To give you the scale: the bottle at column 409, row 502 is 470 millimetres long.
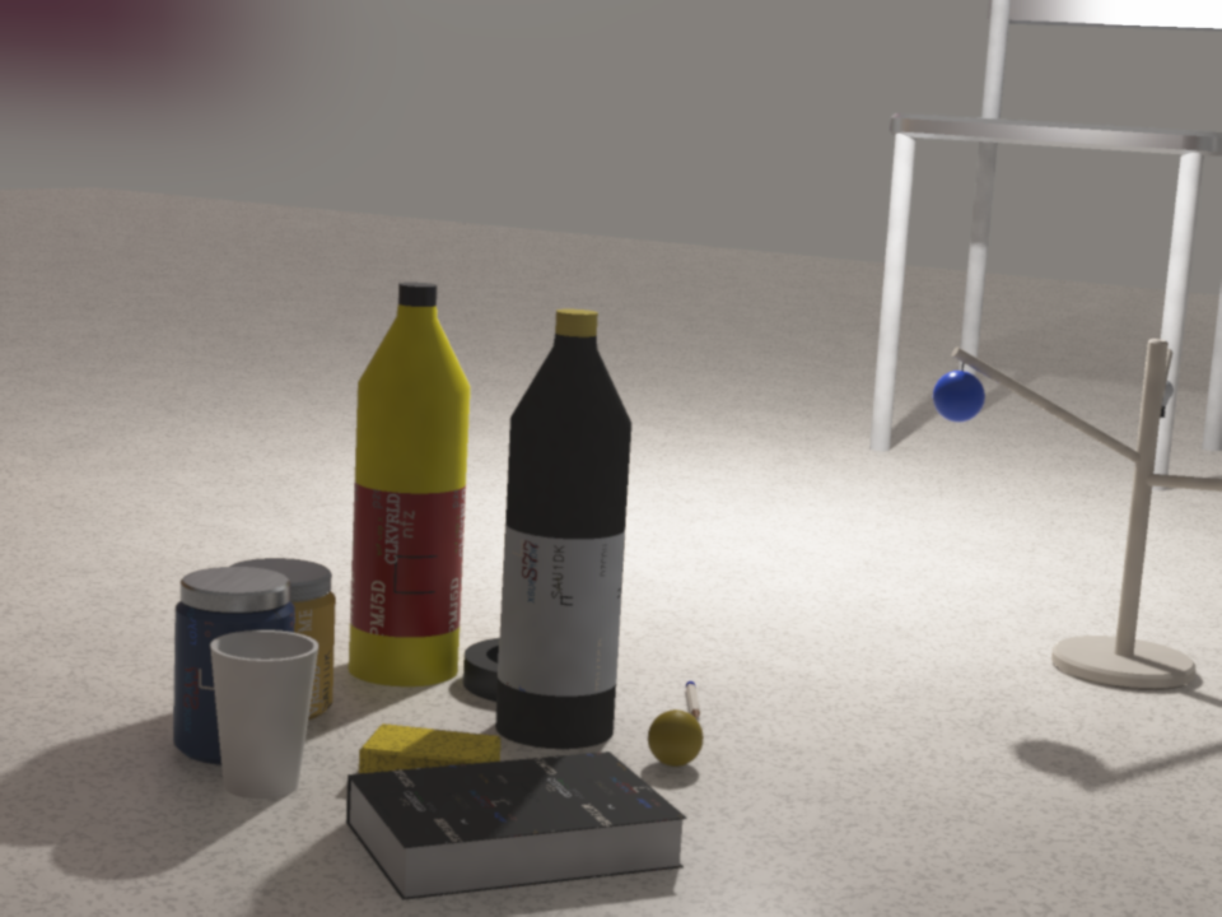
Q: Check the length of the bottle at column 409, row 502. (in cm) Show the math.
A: True span = 47.0 cm (your figure)
No estimate is needed, so the answer is 47.0 cm.
